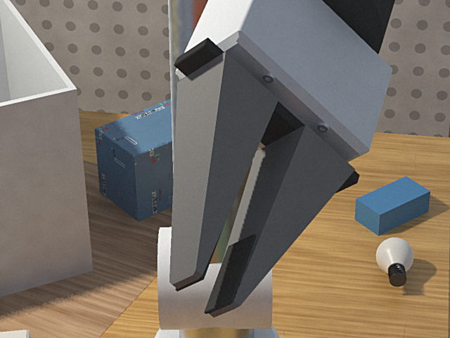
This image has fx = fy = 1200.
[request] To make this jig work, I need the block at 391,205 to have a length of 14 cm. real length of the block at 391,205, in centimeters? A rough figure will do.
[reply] The span of the block at 391,205 along its longest direction is 7 cm.
